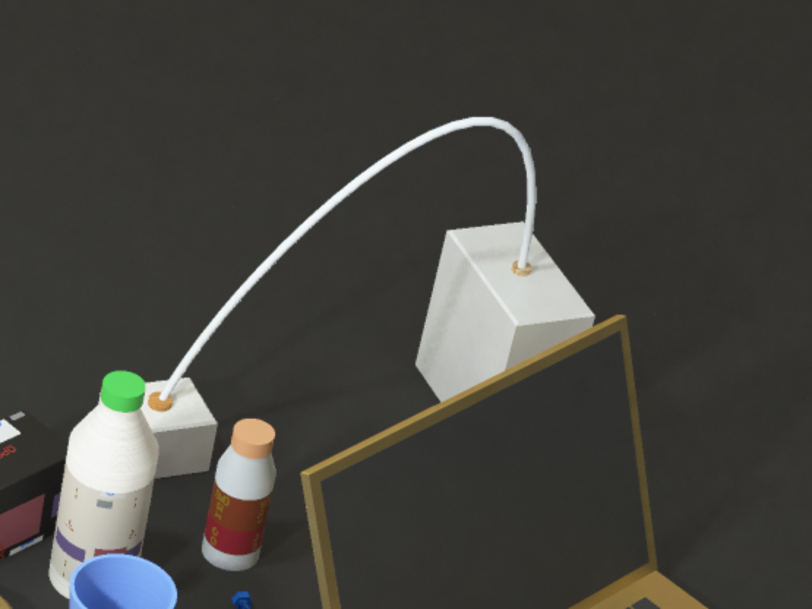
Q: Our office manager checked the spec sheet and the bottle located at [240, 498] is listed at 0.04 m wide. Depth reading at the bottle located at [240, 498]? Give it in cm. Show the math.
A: True size = 4.0 cm (from the question)
Edge pixels: (214, 489), (270, 500)
Size in the image = √((270 - 214)² + (500 - 489)²) = 57 px
Focal length ≈ 3320 px
Depth = focal length · true size / size in the image = 3320 · 4.0 / 57 = 233.0 cm
